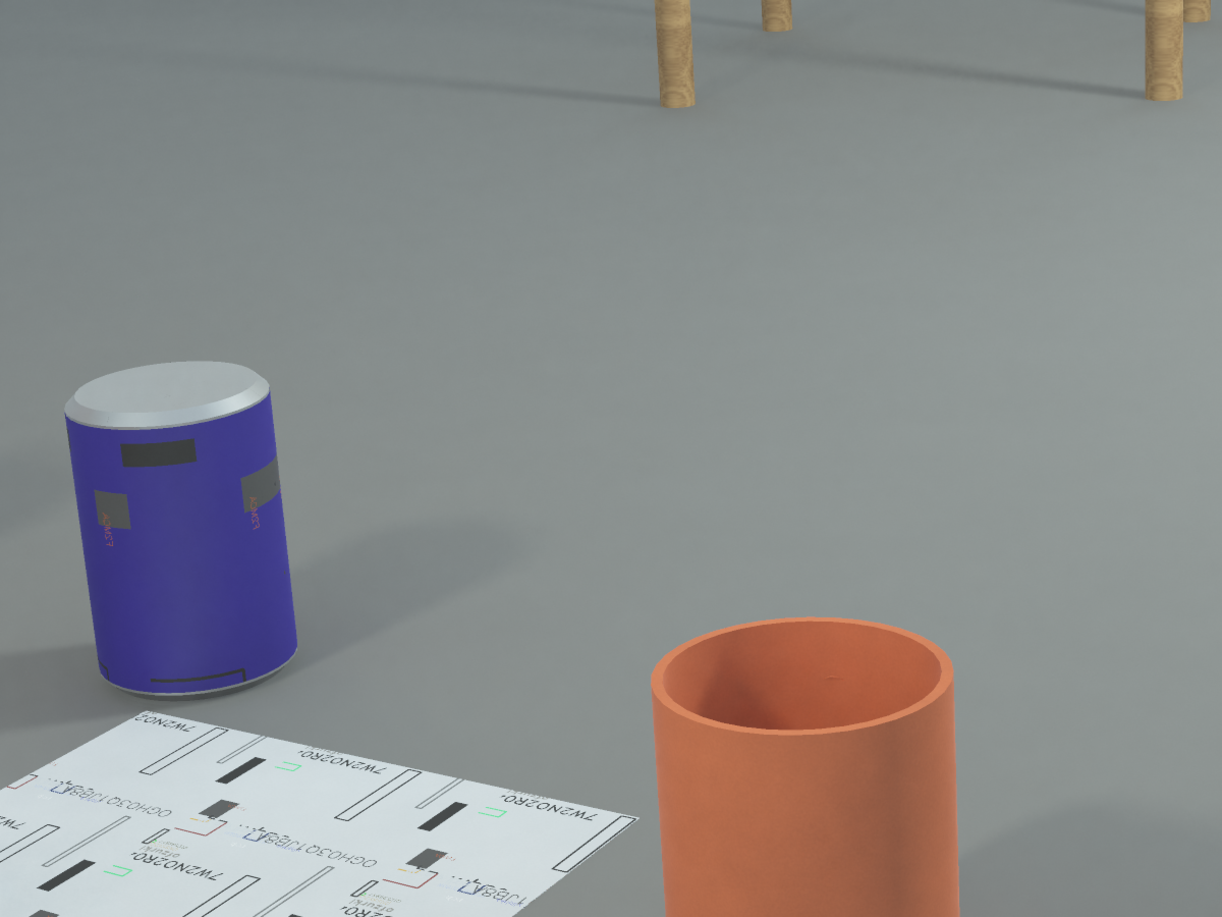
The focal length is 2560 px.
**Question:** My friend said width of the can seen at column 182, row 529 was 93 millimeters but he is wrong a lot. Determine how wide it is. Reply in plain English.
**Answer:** The can seen at column 182, row 529 measures 72 millimeters across.

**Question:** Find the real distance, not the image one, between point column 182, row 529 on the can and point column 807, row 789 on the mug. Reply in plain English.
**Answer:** As the crow flies, point column 182, row 529 on the can to point column 807, row 789 on the mug is 351 millimeters.

